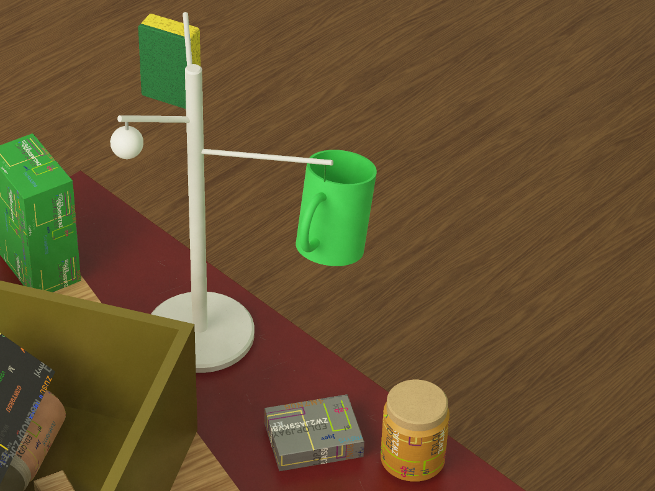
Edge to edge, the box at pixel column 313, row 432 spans 0.1 m.
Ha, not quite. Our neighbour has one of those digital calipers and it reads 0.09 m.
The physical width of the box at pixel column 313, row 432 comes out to 0.09 m.
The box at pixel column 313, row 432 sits 1.91 m from the camera.
